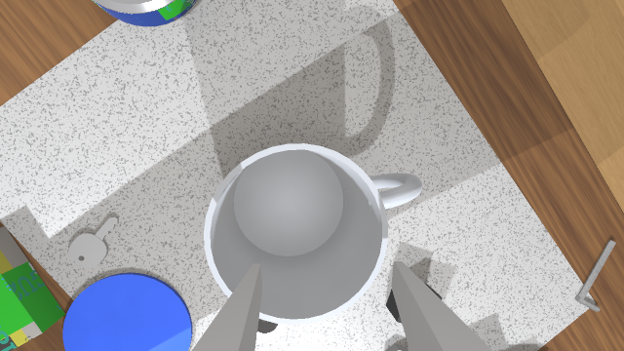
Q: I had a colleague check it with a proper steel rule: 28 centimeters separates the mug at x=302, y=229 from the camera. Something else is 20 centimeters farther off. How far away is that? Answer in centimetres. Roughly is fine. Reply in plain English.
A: That would be 48 centimeters.
